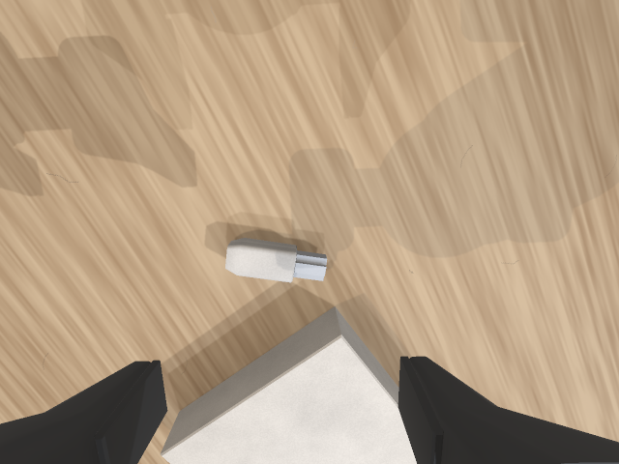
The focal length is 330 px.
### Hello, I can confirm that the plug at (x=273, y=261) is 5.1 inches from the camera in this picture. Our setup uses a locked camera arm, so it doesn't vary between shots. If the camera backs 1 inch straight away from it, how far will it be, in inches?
That would be 6.1 inches.

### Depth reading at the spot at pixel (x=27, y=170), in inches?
Relative to the camera, the spot at pixel (x=27, y=170) sits at a depth of 5.1 inches.

